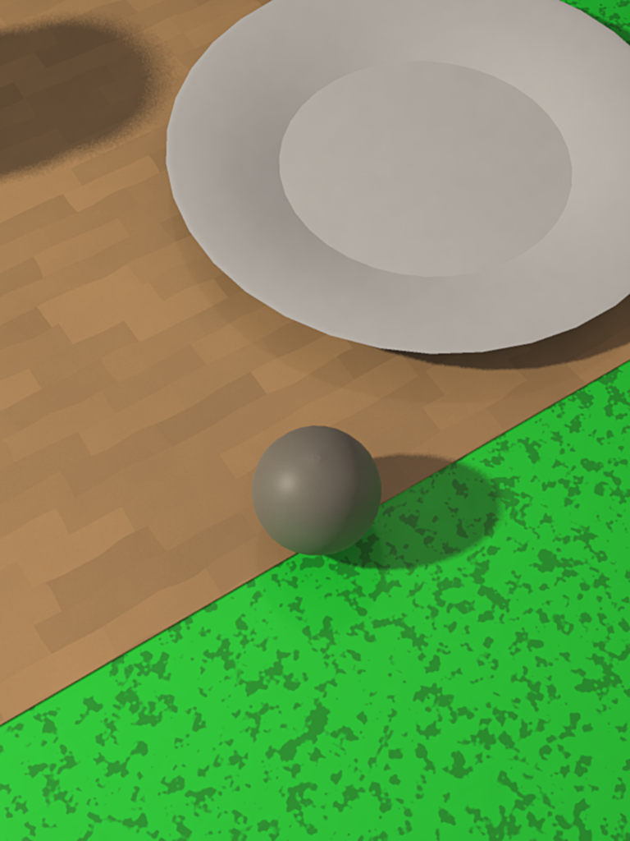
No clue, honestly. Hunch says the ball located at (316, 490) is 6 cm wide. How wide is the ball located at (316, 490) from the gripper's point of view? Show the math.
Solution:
Depth ≈ 38.3 cm
Opposite edges: (252, 490), (381, 490)
Size in the image = 381 − 252 = 129 px
Focal length ≈ 1190 px
Actual size = depth × size in the image / focal length = 38.3 × 129 / 1190 = 4.2 cm
